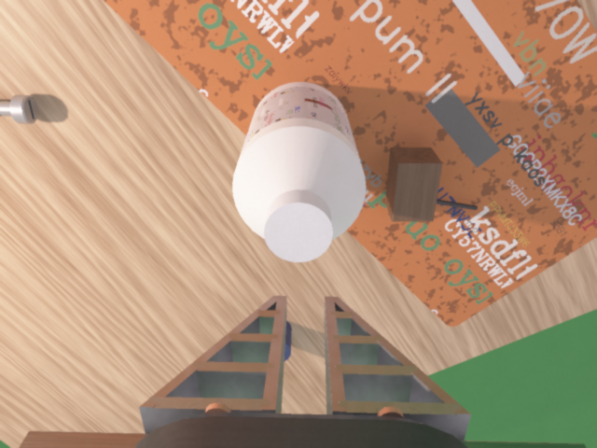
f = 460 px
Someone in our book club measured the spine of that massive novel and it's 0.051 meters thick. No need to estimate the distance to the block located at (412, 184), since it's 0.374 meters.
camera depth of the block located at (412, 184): 0.374 meters
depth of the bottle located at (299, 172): 0.256 meters
